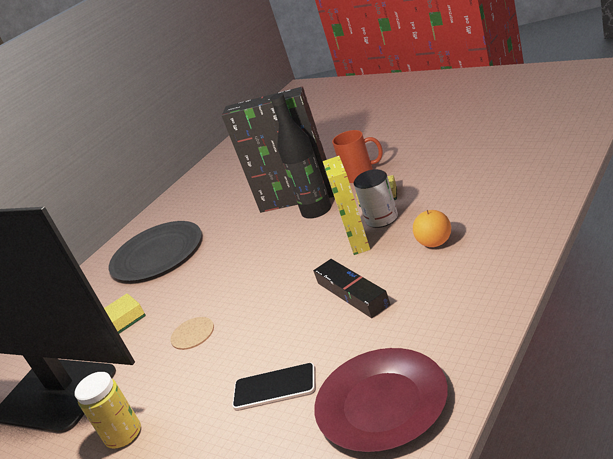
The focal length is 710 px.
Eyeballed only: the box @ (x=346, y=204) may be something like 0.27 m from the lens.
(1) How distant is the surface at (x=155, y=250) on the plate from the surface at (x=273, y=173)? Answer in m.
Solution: 0.36 m
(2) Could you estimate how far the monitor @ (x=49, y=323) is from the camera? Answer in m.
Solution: About 1.25 m.
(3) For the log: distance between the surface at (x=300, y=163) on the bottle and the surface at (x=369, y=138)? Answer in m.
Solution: The distance is about 0.22 m.
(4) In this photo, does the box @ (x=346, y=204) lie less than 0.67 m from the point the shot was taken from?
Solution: no
